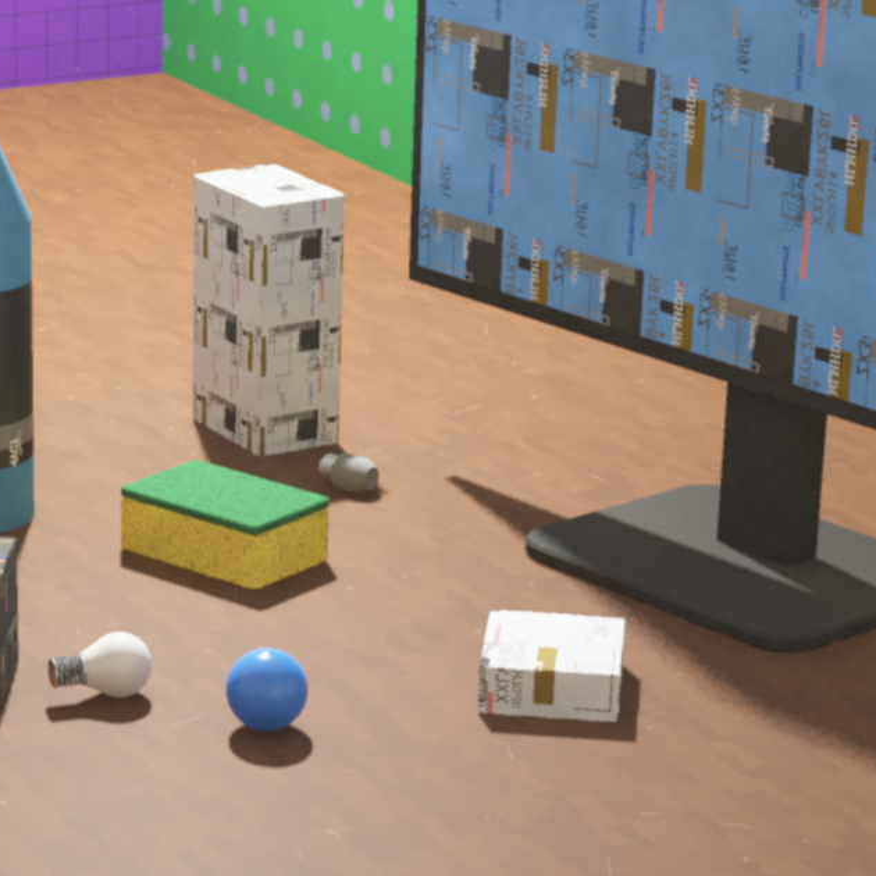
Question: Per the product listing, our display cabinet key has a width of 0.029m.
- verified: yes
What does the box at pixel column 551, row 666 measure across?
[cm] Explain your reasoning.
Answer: Distance ~ 179.7 cm
Endpoints: (481, 661), (620, 670)
Span in pixels = sqrt((620 - 481)**2 + (670 - 661)**2) = 139 px
Focal length ~ 3430 px
Actual span = distance * span in pixels / focal length = 179.7 * 139 / 3430 = 7.3 cm
